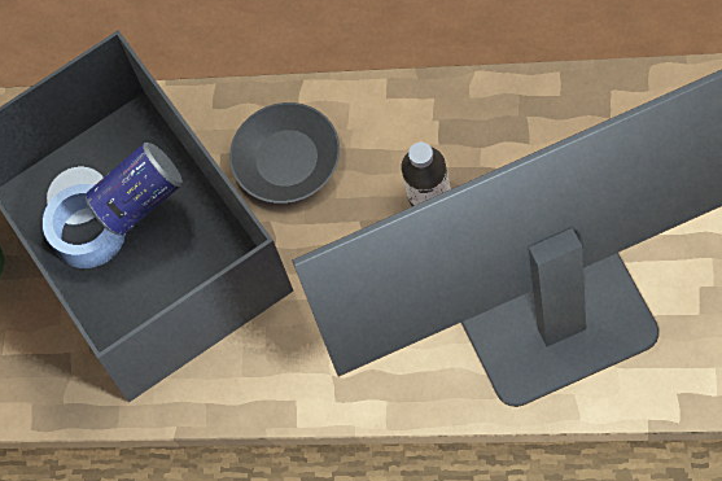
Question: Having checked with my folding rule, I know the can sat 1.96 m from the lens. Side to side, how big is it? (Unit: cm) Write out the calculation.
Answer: Depth ≈ 196.0 cm (your figure)
Opposite edges: (116, 168), (151, 210)
Span in pixels = sqrt((151 - 116)^2 + (210 - 168)^2) = 55 px
Focal length ≈ 1960 px
Physical span = depth * span in pixels / focal length = 196.0 * 55 / 1960 = 5.5 cm
